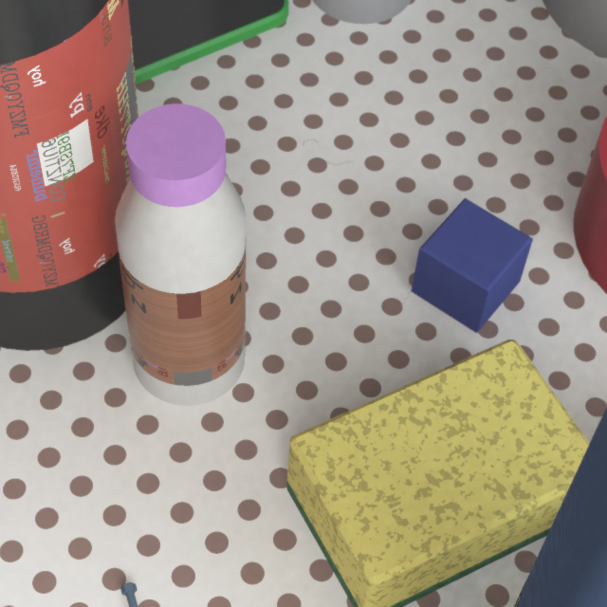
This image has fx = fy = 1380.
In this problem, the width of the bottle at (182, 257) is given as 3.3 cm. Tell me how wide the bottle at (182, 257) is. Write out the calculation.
True size ≈ 3.3 cm (from the question)
There's nothing to calculate: the width is 3.3 cm.
